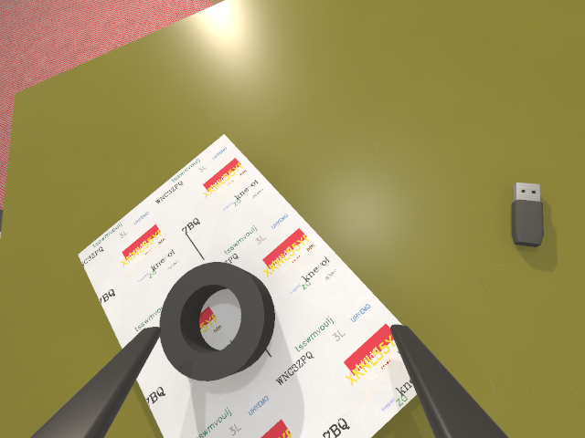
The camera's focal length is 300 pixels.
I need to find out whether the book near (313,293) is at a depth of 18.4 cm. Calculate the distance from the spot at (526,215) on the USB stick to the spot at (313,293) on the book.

They're about 13.1 cm apart.

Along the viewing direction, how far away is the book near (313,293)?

15.7 cm.

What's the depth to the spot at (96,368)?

Its depth is about 20.4 cm.

